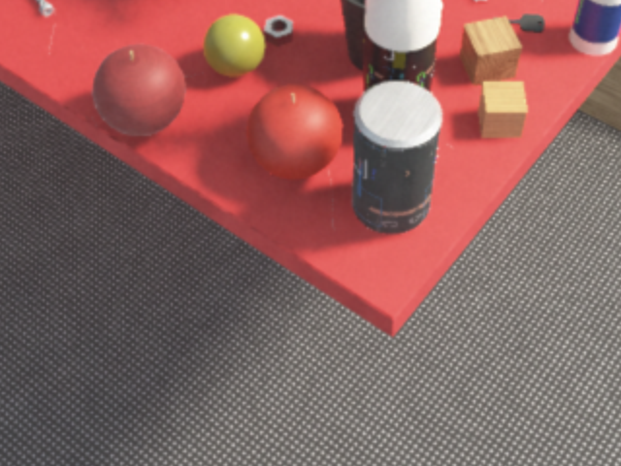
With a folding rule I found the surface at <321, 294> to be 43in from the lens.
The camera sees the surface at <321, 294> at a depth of 43in.
